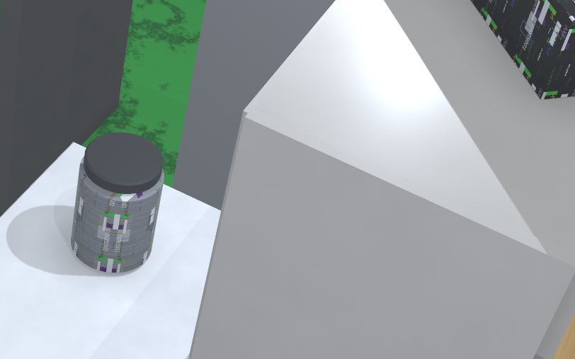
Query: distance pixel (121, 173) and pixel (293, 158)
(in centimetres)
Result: 50 centimeters
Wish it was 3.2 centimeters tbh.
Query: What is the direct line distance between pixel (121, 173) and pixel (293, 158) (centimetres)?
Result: 50 centimeters
